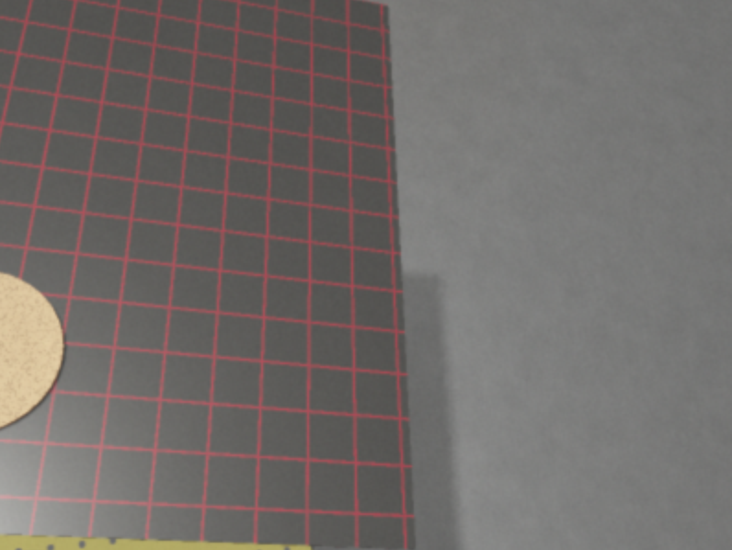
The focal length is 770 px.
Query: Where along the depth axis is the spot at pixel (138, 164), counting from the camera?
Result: approx. 18.7 inches
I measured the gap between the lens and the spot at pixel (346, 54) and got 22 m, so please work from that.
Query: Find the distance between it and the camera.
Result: Roughly 22.4 inches. The 22 m figure must have the wrong number or unit.
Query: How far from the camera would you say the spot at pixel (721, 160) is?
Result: approx. 76.3 inches
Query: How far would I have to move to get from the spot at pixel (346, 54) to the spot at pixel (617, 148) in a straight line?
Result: approx. 56 inches
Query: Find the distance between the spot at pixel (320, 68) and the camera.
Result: approx. 21.8 inches
